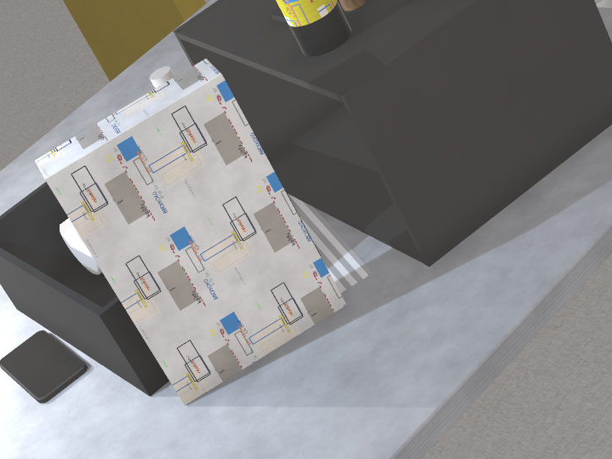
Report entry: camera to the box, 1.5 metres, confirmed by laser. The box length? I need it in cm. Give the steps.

Distance from the camera ≈ 150.0 cm (as stated)
Edge pixels: (122, 108), (269, 353)
Size in the image = √((269 − 122)² + (353 − 108)²) = 286 px
Focal length ≈ 1670 px
Physical size = distance from the camera × size in the image ÷ focal length = 150.0 × 286 ÷ 1670 = 25.7 cm
